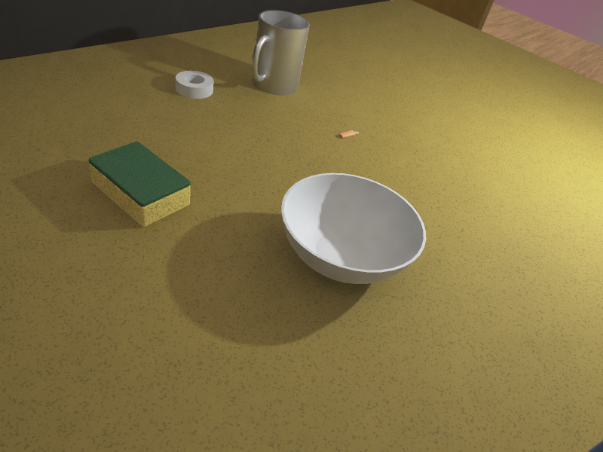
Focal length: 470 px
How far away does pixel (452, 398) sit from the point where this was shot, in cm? 43.8
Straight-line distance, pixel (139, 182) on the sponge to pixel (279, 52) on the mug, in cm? 36.8
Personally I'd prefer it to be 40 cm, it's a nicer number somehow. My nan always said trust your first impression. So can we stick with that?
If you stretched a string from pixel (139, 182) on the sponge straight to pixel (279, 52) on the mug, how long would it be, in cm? 36.8
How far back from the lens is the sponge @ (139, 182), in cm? 53.1
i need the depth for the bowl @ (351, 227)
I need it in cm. 58.4
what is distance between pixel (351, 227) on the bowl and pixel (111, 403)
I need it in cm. 32.8
